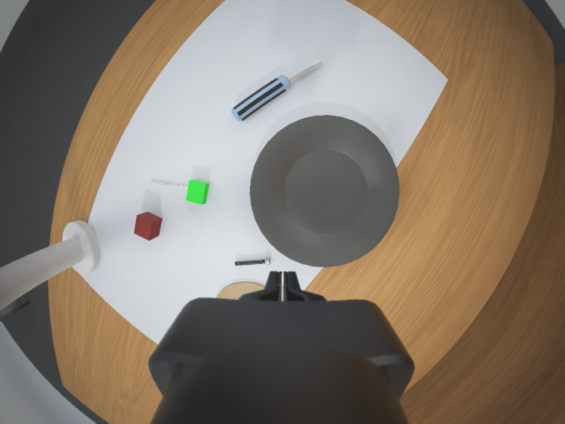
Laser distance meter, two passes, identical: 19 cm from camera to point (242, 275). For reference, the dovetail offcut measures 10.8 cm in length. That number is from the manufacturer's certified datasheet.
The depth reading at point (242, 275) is 19 cm.
